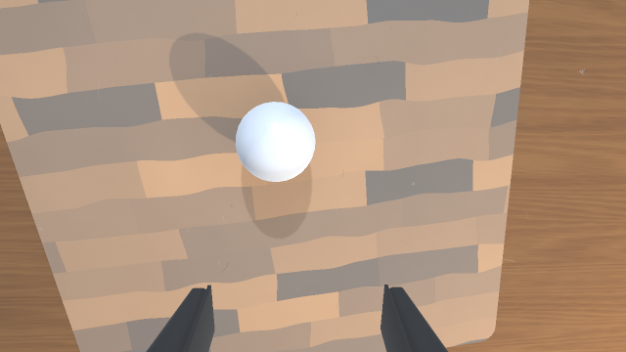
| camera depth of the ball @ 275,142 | 189 mm |
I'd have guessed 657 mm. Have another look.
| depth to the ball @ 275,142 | 189 mm |
